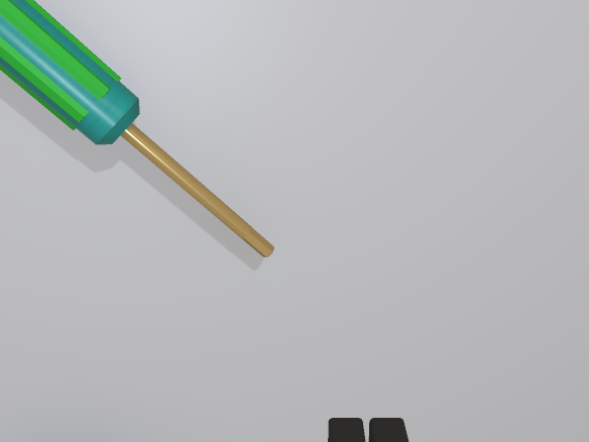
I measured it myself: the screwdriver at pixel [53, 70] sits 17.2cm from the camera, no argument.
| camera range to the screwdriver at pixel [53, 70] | 17.2cm |
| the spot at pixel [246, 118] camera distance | 20.1cm |
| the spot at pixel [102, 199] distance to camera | 20.5cm |
